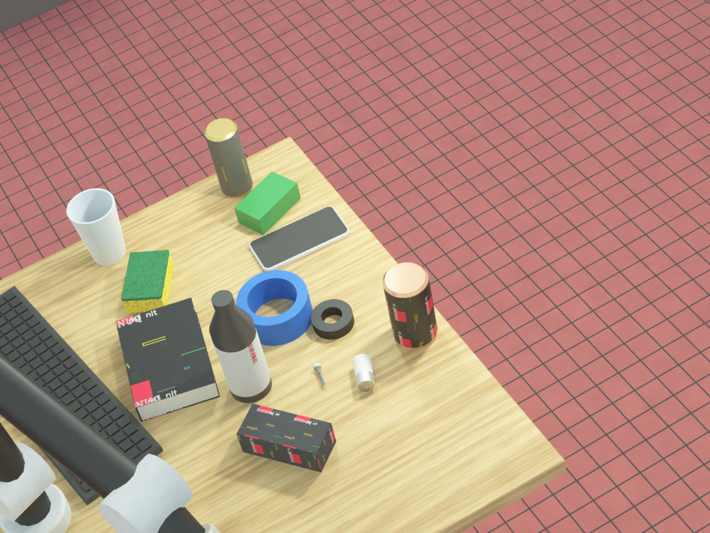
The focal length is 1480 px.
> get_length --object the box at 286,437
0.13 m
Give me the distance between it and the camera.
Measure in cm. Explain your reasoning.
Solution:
Physical span ≈ 13.0 cm (given)
Opposite edges: (240, 425), (332, 449)
Span in pixels = sqrt((332 - 240)^2 + (449 - 425)^2) = 95 px
Depth = focal length * physical span / span in pixels = 1480 * 13.0 / 95 = 202.5 cm
